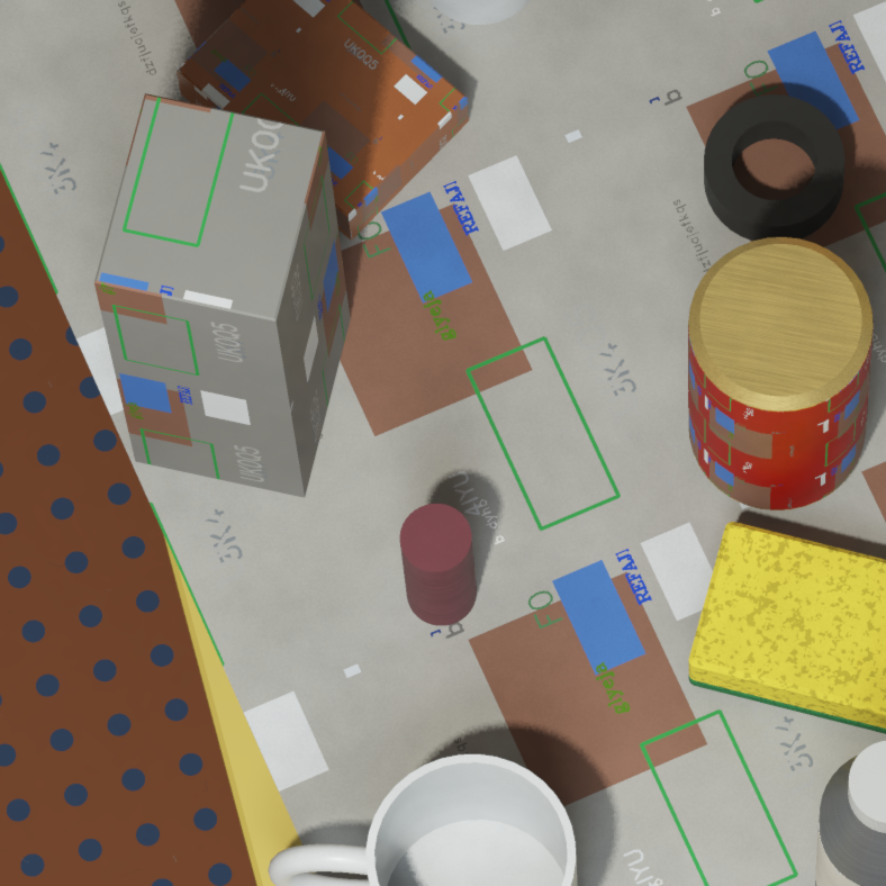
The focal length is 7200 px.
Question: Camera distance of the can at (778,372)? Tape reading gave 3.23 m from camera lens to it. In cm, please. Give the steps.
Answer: Depth = 323.0 cm (your figure)
No estimate is needed, so the answer is 323.0 cm.
